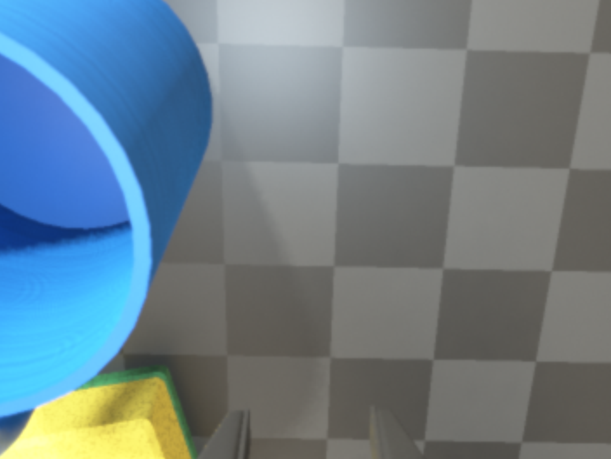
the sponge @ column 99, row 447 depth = 224 mm
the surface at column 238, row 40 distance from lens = 200 mm
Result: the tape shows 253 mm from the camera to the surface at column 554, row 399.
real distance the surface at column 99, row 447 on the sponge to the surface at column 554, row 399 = 154 mm
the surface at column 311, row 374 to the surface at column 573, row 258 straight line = 95 mm
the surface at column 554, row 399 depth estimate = 253 mm
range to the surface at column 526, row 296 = 235 mm
